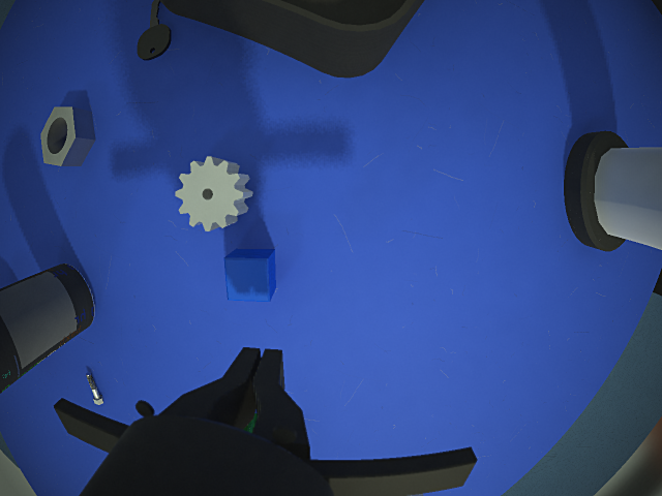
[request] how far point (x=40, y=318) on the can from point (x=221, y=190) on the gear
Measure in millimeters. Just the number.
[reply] 139
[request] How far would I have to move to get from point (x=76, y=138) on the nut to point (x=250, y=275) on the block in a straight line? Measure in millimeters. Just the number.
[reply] 143
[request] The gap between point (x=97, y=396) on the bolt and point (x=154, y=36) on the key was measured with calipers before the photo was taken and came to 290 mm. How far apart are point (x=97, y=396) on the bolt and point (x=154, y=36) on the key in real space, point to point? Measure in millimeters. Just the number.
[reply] 290
